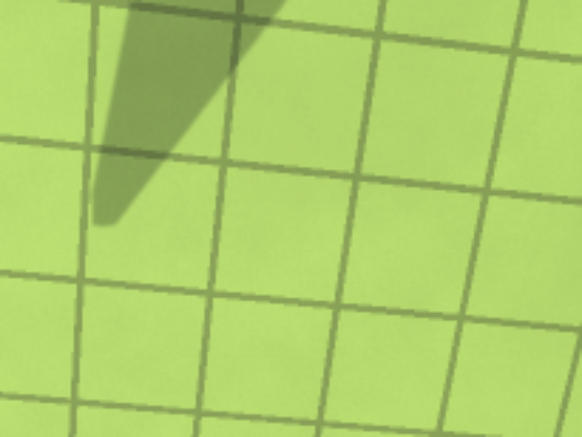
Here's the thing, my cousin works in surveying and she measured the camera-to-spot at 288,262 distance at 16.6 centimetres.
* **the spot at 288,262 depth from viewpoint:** 16.6 centimetres
